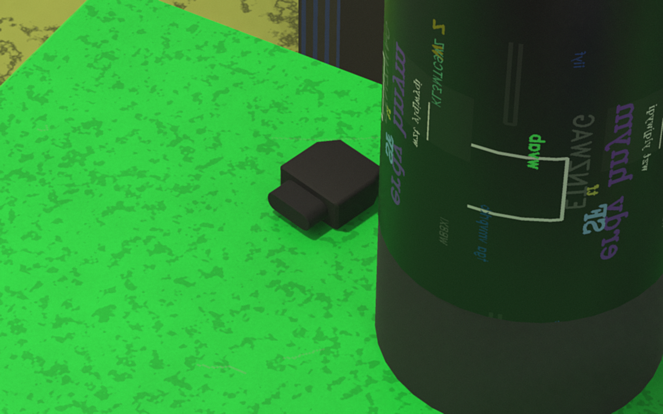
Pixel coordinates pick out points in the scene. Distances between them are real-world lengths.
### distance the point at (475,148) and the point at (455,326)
2.4 inches

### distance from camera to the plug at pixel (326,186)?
29 inches

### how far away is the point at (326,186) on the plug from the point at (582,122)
5.4 inches

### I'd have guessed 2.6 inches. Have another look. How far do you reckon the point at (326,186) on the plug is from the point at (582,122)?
5.4 inches

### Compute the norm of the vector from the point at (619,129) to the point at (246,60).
7.6 inches

